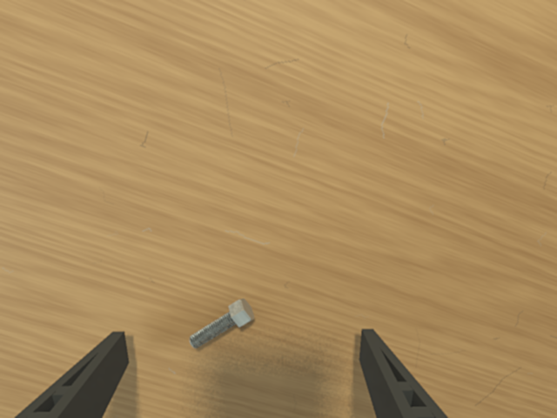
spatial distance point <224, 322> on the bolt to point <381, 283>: 5.6 centimeters
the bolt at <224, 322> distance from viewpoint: 11.5 centimeters
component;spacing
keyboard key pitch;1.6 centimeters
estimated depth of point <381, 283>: 12 centimeters
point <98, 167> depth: 10.5 centimeters
